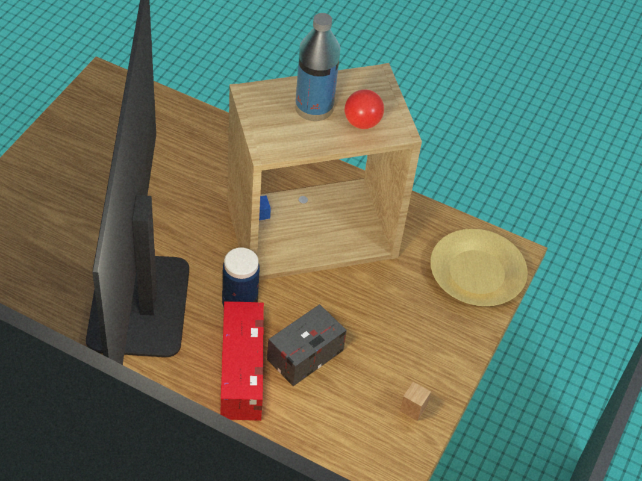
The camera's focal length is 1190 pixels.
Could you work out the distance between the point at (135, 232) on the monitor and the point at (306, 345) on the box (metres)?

0.36 m

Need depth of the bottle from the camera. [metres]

1.94 m

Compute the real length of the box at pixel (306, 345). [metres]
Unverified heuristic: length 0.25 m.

0.14 m

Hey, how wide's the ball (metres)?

0.07 m

